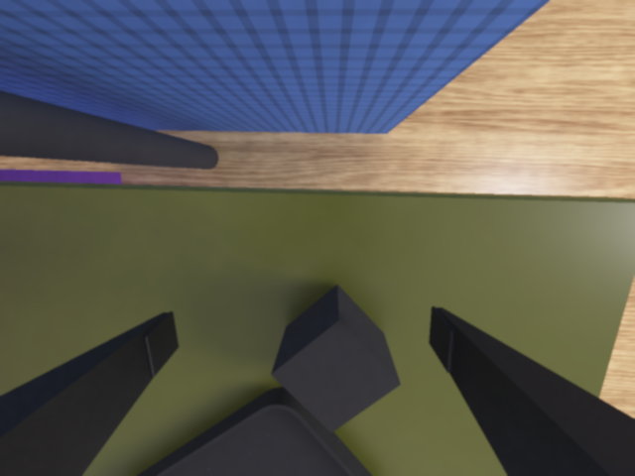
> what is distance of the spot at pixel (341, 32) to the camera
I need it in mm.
302 millimeters
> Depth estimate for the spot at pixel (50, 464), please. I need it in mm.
63 millimeters
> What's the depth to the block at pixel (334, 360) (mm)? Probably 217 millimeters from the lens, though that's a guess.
129 millimeters
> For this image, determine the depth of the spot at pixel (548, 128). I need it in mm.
941 millimeters
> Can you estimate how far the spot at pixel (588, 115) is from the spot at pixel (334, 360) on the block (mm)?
1299 millimeters
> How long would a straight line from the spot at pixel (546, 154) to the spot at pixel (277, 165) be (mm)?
953 millimeters
